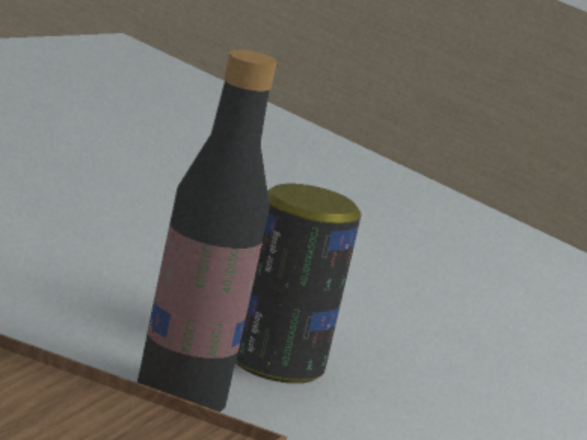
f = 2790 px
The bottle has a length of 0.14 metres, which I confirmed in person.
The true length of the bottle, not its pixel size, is 0.14 metres.
